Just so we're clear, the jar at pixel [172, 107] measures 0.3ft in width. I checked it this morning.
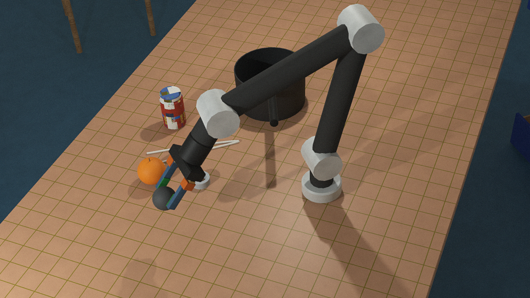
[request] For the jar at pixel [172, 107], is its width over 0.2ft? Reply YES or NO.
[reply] YES
